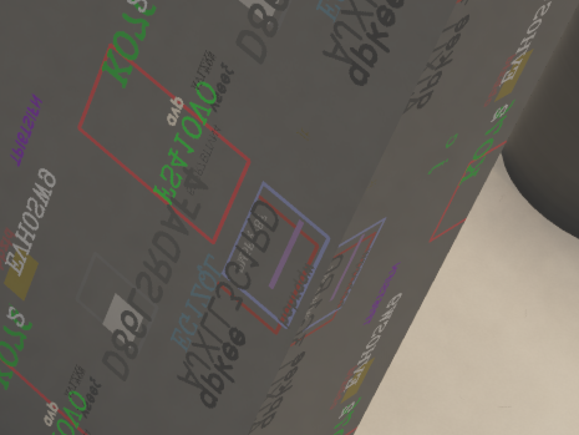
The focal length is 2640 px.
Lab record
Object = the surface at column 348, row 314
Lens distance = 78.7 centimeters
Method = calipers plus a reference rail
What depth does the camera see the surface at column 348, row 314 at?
78.7 centimeters
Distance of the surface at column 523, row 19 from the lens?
73.5 centimeters
